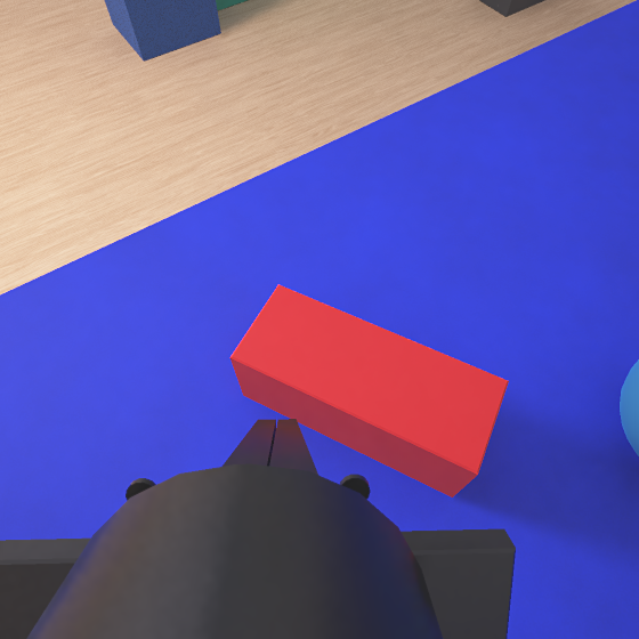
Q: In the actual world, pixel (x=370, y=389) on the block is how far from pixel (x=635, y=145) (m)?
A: 0.273
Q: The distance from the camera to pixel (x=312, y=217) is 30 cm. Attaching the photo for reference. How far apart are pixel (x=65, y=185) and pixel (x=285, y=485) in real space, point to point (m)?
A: 1.325
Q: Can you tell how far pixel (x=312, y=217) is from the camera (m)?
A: 0.3
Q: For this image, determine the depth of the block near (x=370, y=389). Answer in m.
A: 0.197
